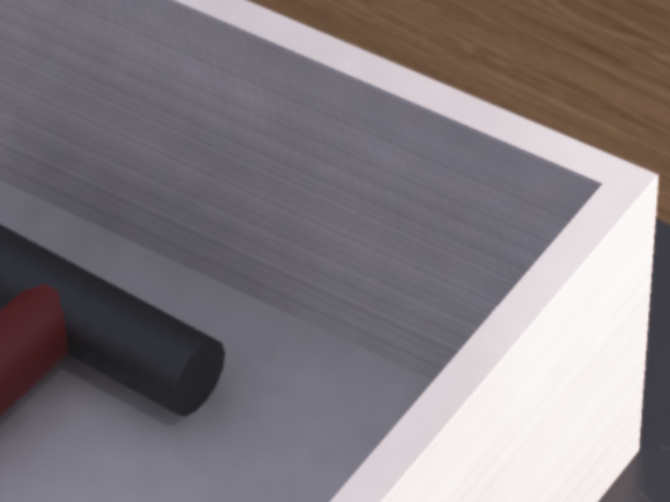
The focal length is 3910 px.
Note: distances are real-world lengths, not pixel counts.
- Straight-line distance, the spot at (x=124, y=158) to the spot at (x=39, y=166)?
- 42 millimeters
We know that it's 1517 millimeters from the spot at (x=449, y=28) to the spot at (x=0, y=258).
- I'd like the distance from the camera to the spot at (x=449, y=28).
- 2748 millimeters
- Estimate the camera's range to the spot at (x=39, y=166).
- 1296 millimeters
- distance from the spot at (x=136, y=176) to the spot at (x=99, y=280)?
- 42 millimeters
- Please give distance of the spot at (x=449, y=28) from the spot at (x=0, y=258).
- 1517 millimeters
